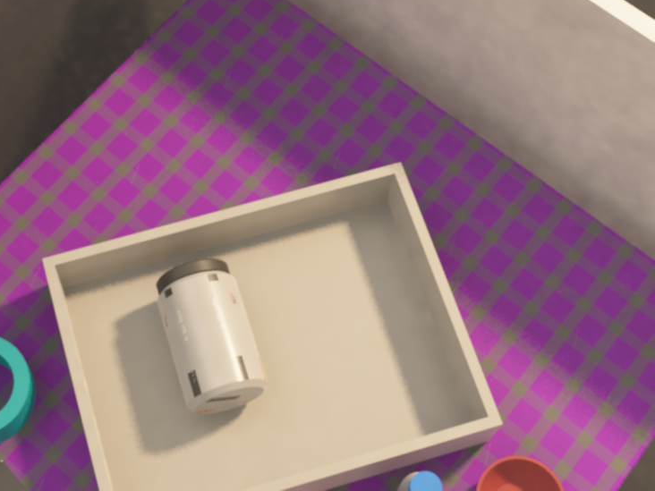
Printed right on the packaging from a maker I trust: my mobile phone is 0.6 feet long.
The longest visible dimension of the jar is 0.5 feet.
